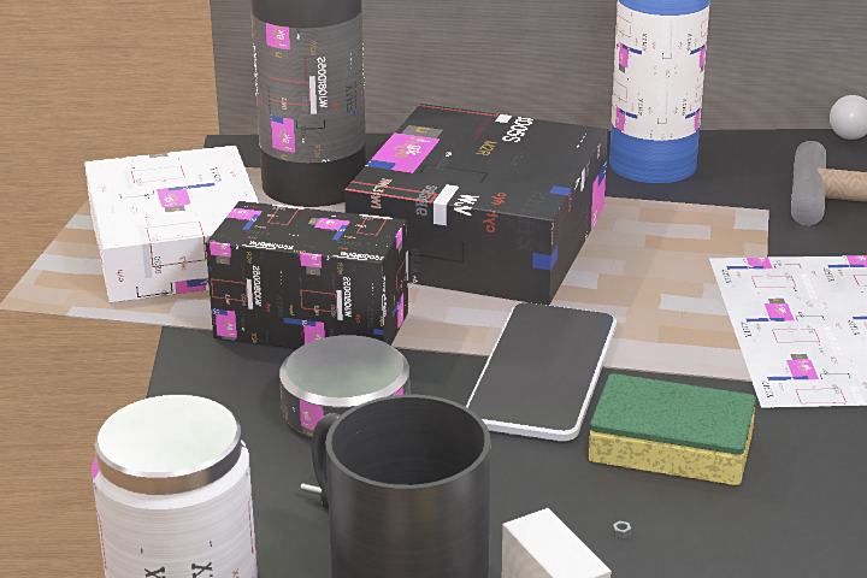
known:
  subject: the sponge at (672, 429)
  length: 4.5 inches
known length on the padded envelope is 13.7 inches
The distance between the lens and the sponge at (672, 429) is 47.3 inches.
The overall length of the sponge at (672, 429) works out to 4.5 inches.
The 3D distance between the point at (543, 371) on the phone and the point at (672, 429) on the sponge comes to 5.8 inches.
